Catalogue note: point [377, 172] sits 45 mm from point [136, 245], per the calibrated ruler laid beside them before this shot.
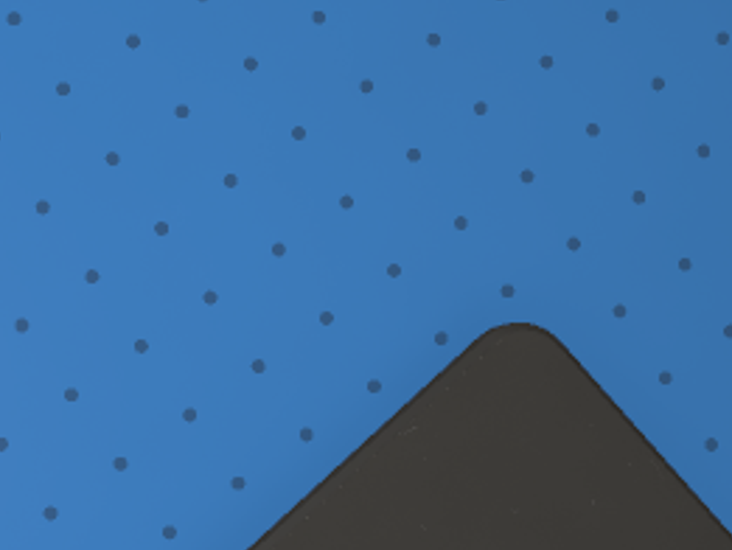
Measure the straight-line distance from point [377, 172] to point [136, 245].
45 mm.

